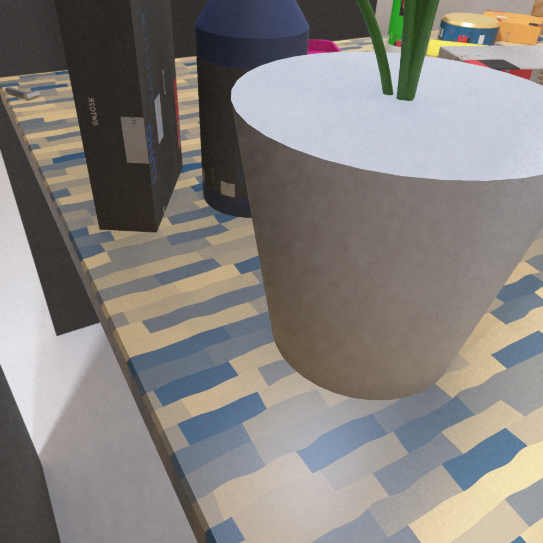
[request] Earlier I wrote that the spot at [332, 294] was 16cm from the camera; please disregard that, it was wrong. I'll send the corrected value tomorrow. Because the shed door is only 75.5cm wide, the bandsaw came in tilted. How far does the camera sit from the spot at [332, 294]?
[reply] Roughly 19.1cm.
